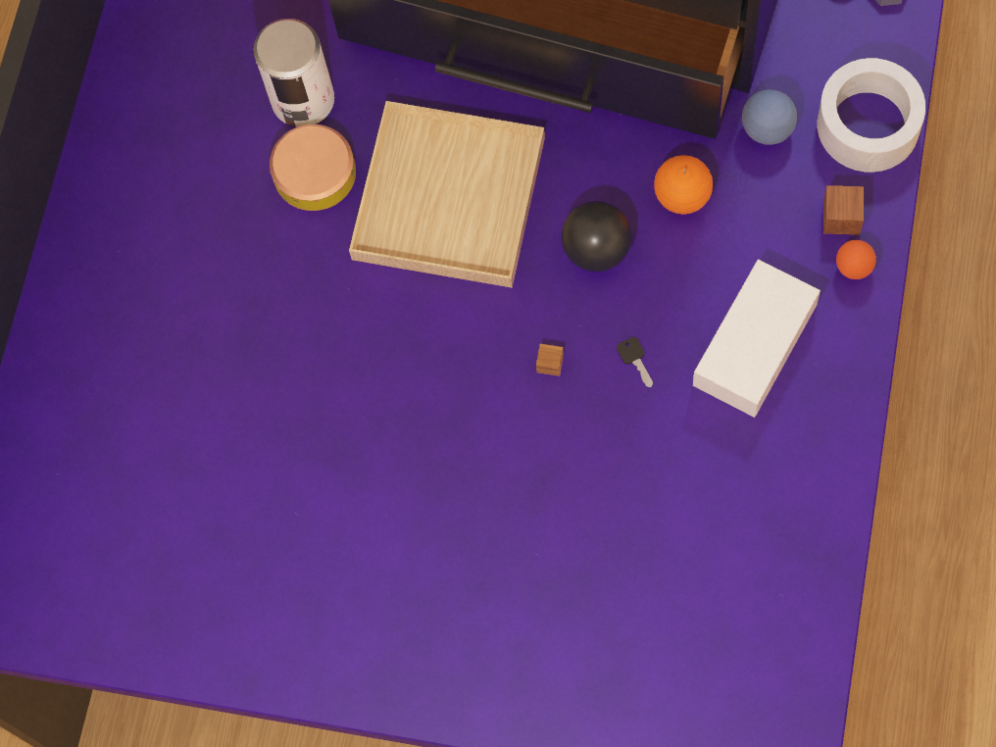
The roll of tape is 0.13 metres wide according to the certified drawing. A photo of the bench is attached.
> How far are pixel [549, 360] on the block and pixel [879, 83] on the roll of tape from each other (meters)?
approx. 0.57 metres
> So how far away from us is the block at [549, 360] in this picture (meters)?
approx. 2.65 metres
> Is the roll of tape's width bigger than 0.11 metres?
yes
